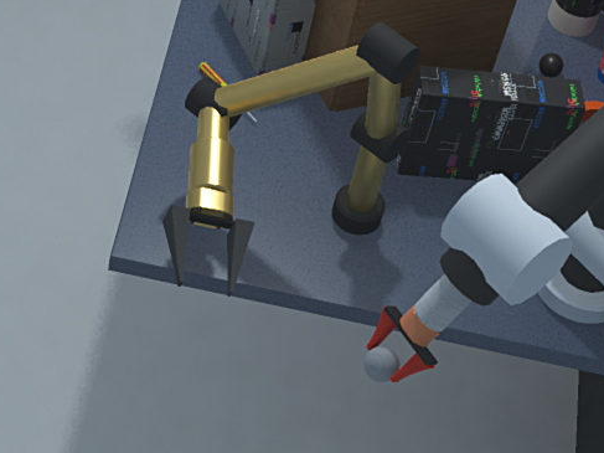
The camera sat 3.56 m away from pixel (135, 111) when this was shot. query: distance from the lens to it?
3.56 m
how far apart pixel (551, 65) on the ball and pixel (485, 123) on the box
approx. 0.3 m
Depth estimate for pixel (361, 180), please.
approx. 2.45 m
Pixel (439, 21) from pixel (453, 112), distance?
approx. 0.17 m
